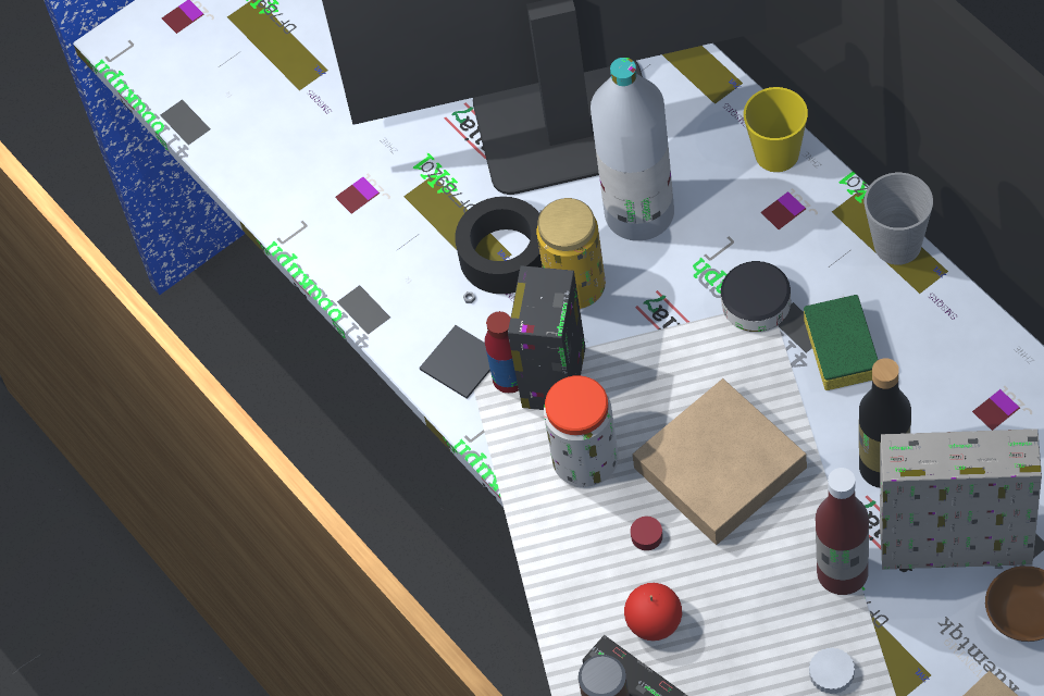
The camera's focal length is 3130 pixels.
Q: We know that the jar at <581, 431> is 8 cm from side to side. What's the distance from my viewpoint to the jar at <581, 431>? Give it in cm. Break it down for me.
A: Real span ≈ 8.0 cm (as stated)
Opposite edges: (548, 437), (614, 425)
Span in the image = √((614 − 548)² + (437 − 425)²) = 67 px
Depth = focal length × real span / span in the image = 3130 × 8.0 / 67 = 373.7 cm
